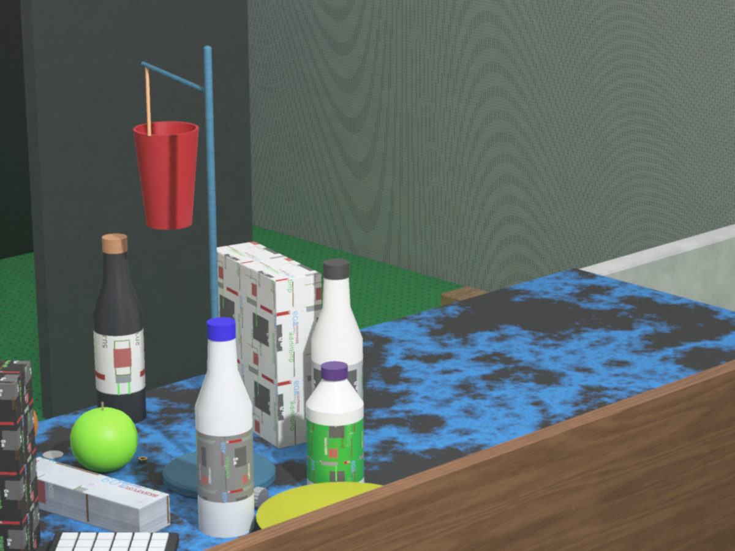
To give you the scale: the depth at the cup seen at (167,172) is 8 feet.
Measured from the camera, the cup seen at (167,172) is 8 feet away.
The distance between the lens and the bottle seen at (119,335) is 8 feet.
